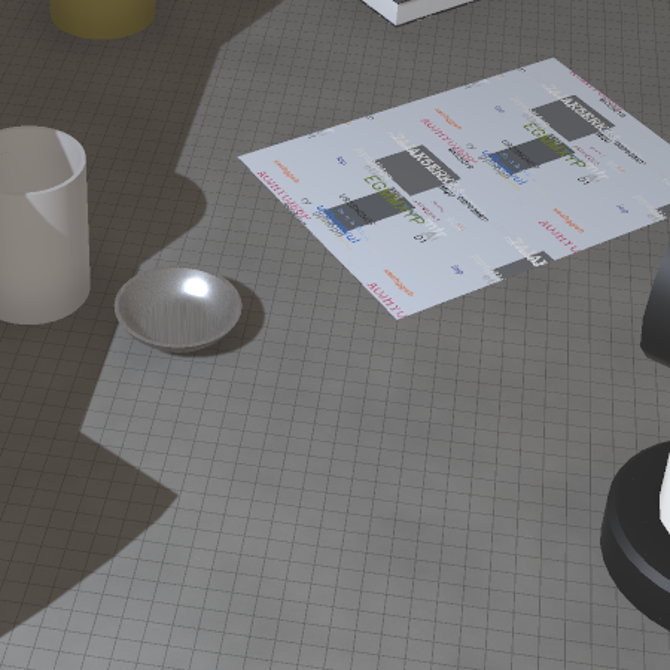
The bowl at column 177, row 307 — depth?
1127mm.
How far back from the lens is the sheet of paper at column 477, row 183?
1253mm.
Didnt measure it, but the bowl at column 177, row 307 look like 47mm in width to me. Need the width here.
81mm.
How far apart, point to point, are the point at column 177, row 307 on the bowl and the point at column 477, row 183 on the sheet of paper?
261mm.
